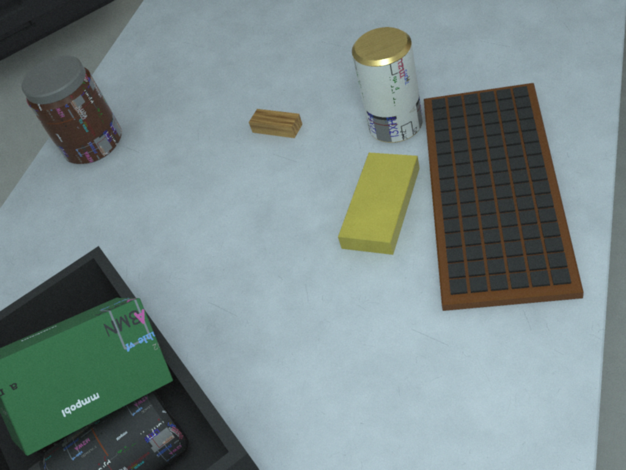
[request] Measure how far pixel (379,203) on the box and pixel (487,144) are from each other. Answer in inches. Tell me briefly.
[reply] I get 5.6 inches.
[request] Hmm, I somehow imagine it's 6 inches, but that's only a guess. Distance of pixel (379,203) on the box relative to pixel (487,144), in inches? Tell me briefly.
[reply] Somewhere around 5.6 inches.
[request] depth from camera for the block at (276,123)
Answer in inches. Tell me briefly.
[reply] Estimated at 36 inches.
